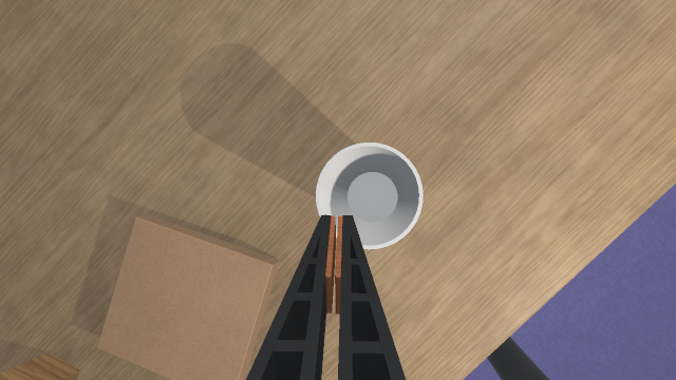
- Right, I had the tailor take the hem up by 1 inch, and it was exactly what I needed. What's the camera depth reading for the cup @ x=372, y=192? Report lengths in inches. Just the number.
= 13
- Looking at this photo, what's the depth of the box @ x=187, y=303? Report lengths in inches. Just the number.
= 13.2
